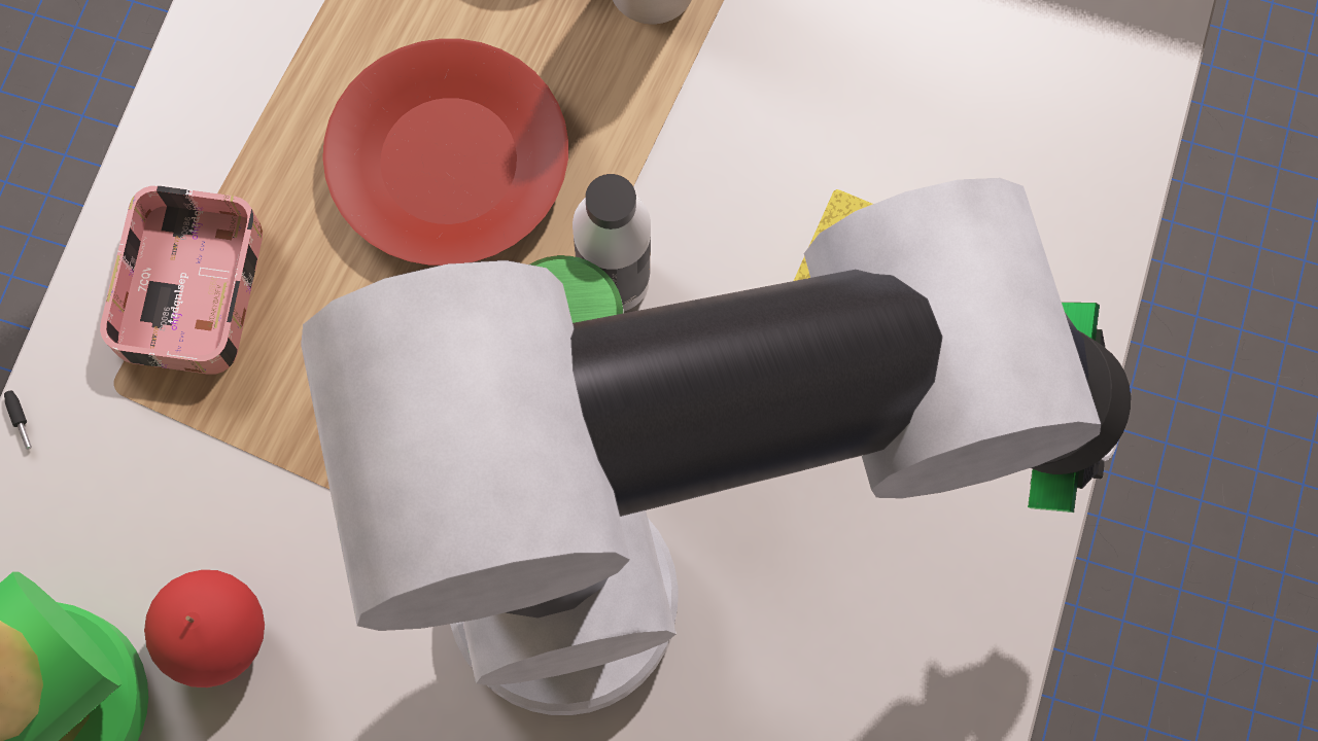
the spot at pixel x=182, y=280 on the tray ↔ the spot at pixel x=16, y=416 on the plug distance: 13.6cm
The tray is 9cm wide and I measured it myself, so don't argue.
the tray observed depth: 118.1cm
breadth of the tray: 9cm
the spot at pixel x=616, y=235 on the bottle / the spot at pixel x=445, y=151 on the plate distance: 19.8cm
